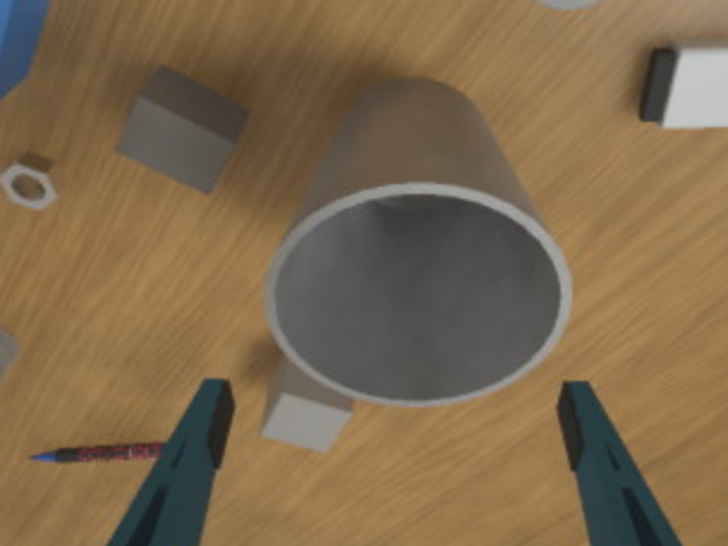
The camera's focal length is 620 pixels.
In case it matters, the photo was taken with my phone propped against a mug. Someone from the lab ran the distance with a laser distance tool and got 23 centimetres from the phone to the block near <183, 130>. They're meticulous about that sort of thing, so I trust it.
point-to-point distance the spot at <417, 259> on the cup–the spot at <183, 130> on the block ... 10.4 centimetres
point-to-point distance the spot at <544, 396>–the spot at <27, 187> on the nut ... 29 centimetres
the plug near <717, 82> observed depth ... 22.2 centimetres
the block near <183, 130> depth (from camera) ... 23 centimetres
